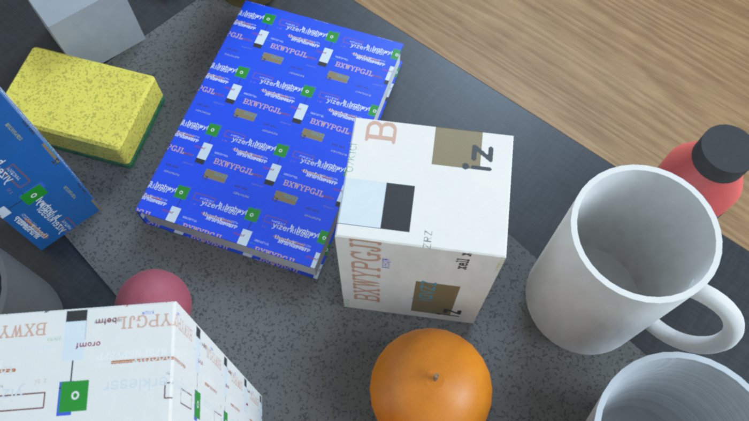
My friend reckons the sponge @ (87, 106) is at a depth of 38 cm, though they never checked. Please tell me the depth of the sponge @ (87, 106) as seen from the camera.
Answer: around 47.7 cm
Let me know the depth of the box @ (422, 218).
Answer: around 34.1 cm
